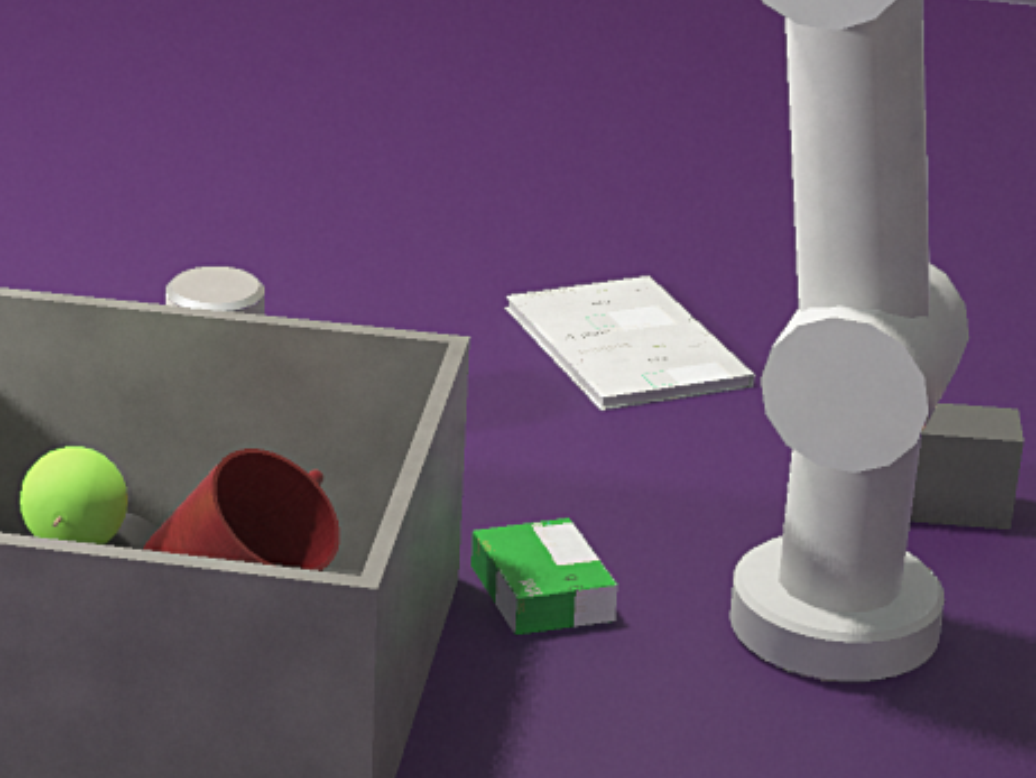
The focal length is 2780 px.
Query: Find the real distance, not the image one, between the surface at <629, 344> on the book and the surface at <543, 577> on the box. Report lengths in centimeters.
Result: 37
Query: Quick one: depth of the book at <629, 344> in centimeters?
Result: 203
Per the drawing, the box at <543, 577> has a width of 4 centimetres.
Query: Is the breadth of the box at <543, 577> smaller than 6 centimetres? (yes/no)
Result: Yes.
